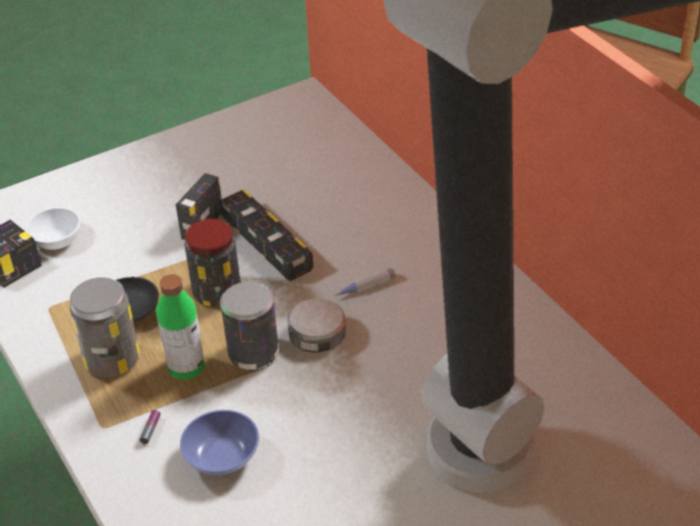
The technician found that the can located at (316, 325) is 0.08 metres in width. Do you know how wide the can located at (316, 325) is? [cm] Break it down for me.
Real span ≈ 8.0 cm (from the question)
Answer: 8.0 cm
